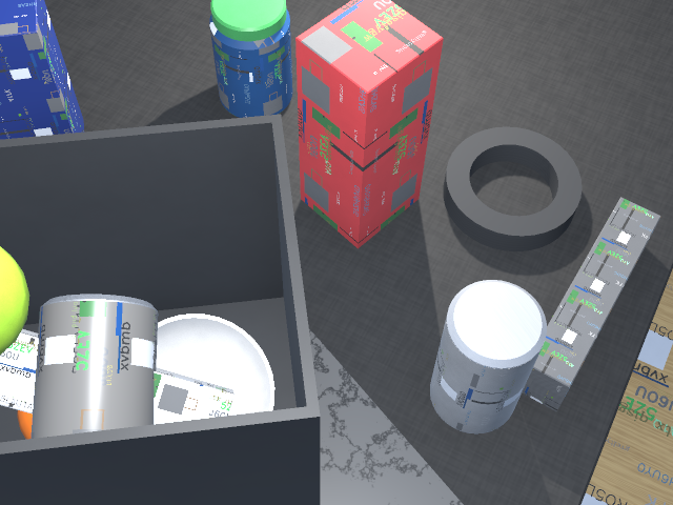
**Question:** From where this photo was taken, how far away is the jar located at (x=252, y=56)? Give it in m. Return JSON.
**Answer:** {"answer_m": 0.782}

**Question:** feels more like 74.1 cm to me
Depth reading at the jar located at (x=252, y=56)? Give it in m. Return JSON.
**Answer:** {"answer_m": 0.782}

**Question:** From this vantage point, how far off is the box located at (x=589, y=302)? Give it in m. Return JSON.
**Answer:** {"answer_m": 0.708}

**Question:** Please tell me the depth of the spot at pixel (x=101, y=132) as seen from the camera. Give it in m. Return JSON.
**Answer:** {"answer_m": 0.566}

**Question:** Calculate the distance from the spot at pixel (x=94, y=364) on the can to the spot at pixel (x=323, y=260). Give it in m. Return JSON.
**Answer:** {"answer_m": 0.265}

